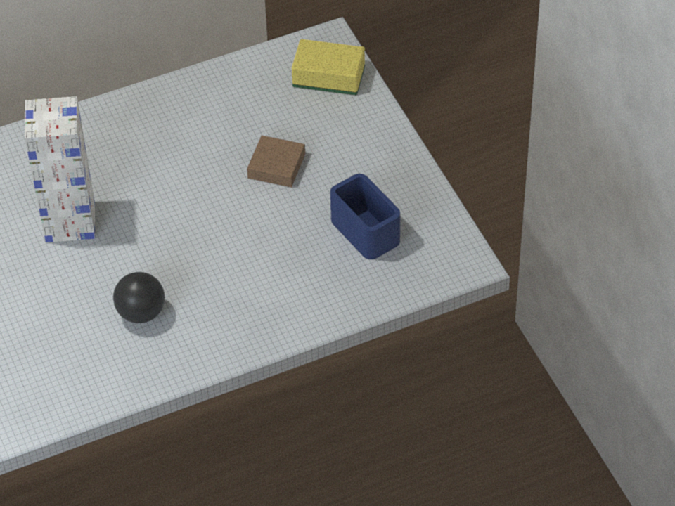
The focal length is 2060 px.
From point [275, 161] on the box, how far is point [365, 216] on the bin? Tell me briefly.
~0.15m
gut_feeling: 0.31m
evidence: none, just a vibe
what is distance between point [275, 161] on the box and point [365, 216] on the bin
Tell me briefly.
Straight line: 0.15m.
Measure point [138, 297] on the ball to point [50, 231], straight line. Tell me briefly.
Around 0.2m, point to point.
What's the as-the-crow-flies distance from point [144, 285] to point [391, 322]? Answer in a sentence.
I'd say 0.32m.
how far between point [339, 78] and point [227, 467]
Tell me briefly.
Estimated: 0.98m.
